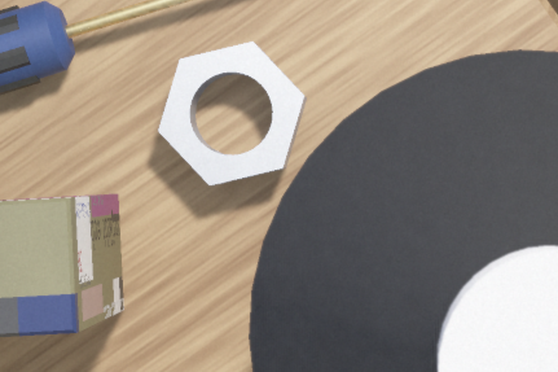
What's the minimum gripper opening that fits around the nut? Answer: Around 3.7 cm across.
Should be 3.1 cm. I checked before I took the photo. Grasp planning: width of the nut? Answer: The answer is 3.1 cm.
